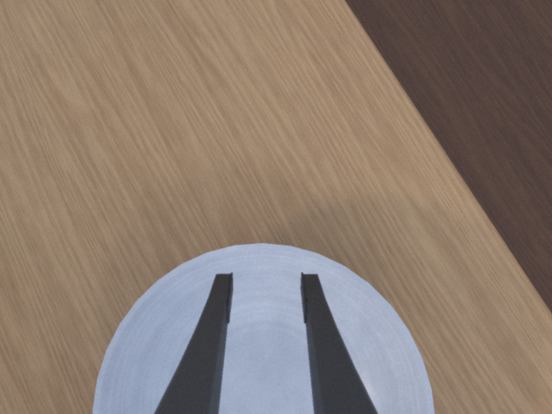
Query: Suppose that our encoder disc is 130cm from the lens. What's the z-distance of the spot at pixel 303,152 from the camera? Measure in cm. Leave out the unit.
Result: 27.4
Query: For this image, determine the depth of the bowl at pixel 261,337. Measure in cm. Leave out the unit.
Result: 25.6
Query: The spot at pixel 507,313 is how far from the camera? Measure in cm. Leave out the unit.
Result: 25.2
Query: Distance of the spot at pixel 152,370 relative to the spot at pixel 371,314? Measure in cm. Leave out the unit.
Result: 12.6
